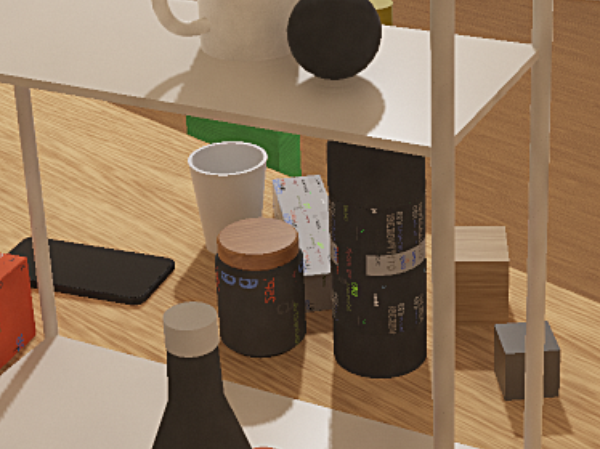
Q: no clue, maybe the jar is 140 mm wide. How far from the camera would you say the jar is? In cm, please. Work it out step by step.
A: Physical span ≈ 7.0 cm
Edge pixels: (217, 289), (304, 285)
Span in the image = √((304 − 217)² + (289 − 285)²) = 87 px
Focal length ≈ 1410 px
Distance = focal length × physical span ÷ span in the image = 1410 × 7.0 ÷ 87 = 113.4 cm
